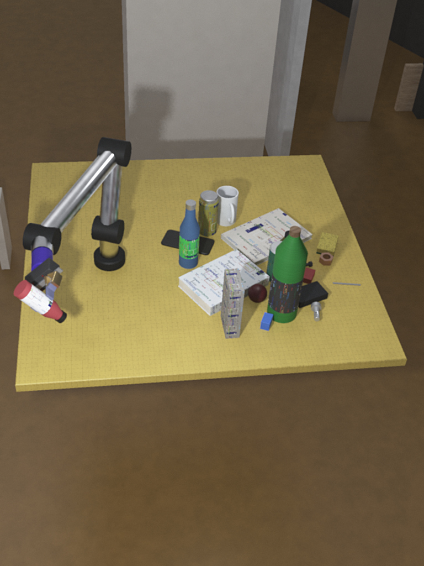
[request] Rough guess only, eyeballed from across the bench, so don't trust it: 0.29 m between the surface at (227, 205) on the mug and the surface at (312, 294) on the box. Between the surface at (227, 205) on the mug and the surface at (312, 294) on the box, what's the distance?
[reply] approximately 0.42 m
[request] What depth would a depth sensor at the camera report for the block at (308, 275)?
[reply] approximately 2.29 m
